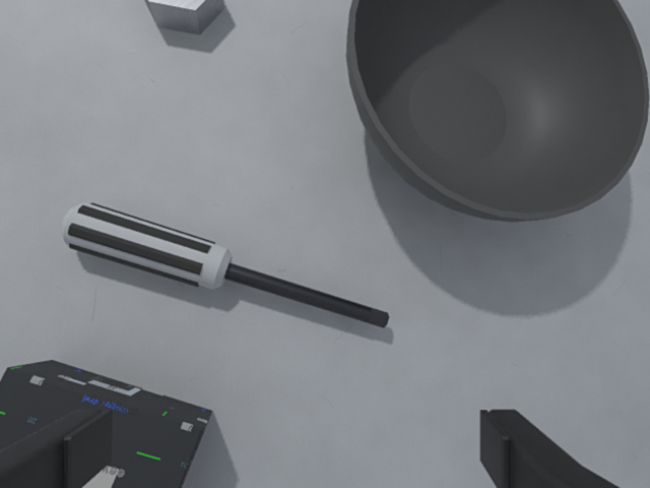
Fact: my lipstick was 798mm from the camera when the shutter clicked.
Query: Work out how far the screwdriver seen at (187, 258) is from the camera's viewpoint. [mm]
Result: Roughly 205mm from the viewpoint.
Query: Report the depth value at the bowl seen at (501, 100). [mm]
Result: Somewhere near 268mm.
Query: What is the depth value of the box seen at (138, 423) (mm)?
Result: Roughly 174mm.
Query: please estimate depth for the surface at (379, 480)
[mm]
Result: Maybe 221mm.
